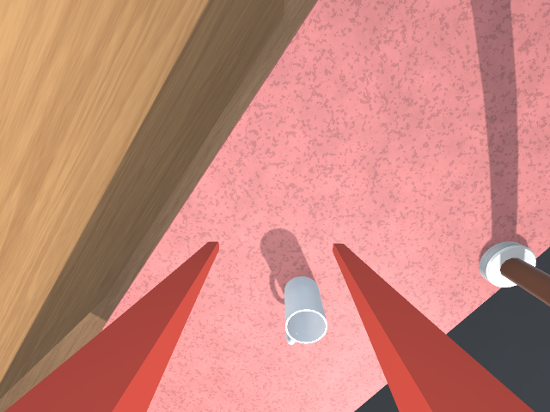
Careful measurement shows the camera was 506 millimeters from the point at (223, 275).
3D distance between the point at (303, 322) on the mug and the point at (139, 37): 583 millimeters
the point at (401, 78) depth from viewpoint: 396 millimeters
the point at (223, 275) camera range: 506 millimeters
